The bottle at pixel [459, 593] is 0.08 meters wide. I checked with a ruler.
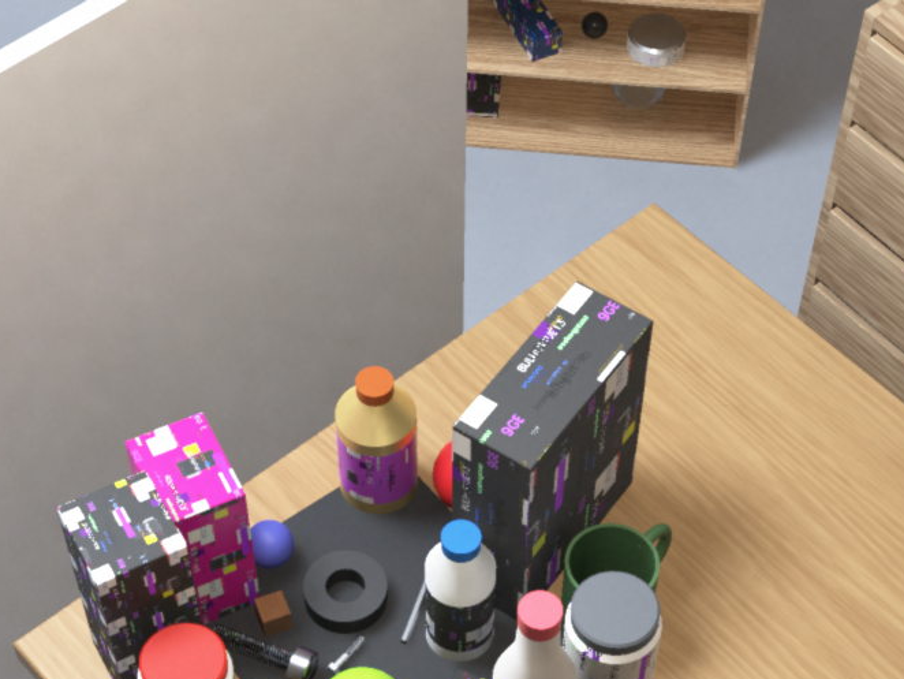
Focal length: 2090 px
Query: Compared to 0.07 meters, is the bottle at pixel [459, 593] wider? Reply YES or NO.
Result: YES.
